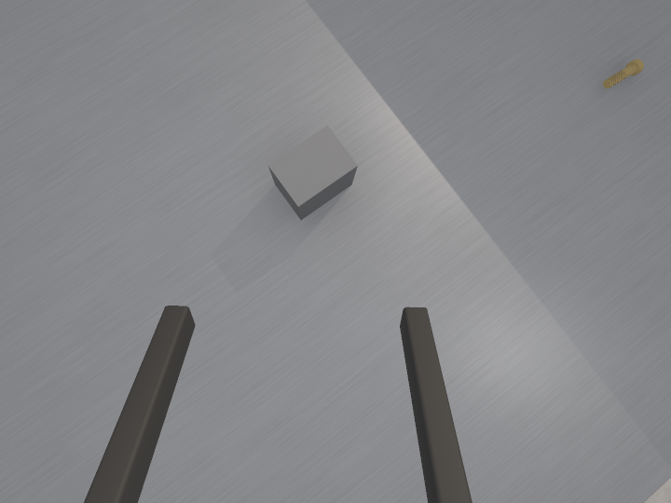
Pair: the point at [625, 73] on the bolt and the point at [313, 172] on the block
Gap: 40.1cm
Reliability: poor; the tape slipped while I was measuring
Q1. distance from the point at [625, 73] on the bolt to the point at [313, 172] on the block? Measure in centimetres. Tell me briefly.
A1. I get 21.8cm.

